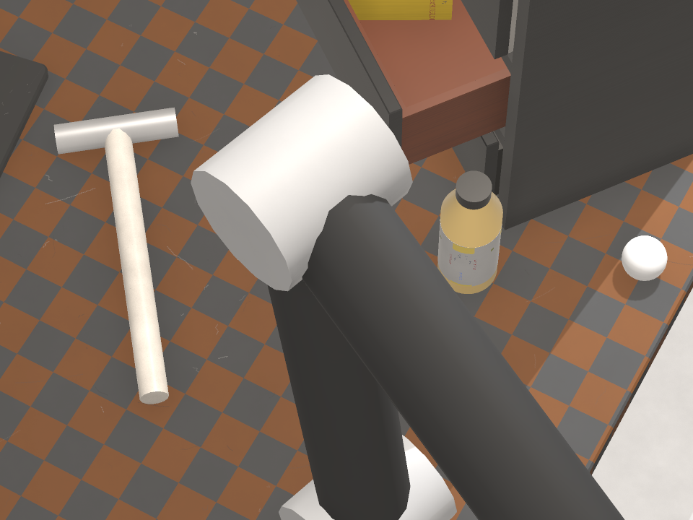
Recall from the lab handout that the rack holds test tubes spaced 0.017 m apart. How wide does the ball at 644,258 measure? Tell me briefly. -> Width-wise, the ball at 644,258 comes in at 0.04 m.
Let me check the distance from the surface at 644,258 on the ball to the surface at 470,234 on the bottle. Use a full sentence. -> Measured in 3D, the distance from the surface at 644,258 on the ball to the surface at 470,234 on the bottle is 0.17 m.
